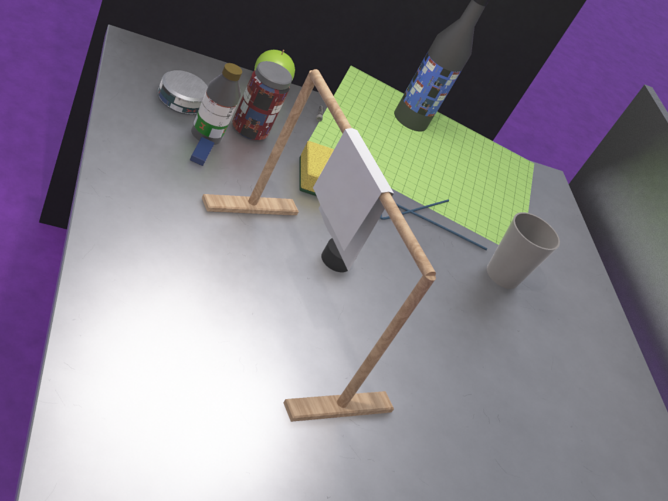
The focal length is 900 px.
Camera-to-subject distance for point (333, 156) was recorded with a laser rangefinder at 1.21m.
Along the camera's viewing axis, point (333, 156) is 1.21m out.
